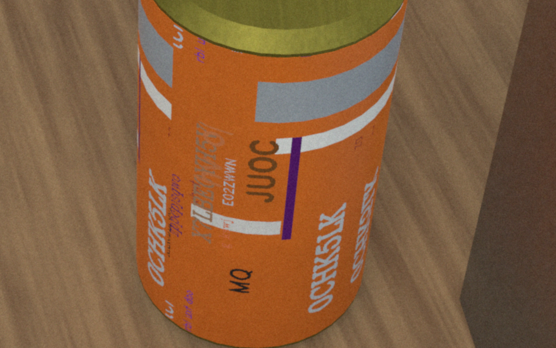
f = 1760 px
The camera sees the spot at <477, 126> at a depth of 55.9 cm.
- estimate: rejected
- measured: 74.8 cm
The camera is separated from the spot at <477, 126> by 74.8 cm.
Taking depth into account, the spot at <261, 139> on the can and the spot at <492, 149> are 19.4 cm apart.
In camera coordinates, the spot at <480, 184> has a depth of 72.6 cm.
